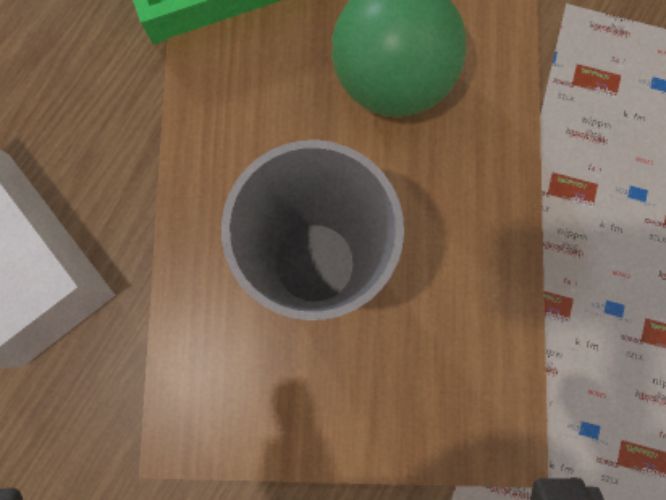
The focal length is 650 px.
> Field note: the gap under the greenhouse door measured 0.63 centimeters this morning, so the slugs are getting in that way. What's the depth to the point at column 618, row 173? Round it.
Approx. 36 centimeters.
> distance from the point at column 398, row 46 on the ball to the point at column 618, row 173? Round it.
Approx. 15 centimeters.
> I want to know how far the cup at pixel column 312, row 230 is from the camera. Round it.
Approx. 34 centimeters.
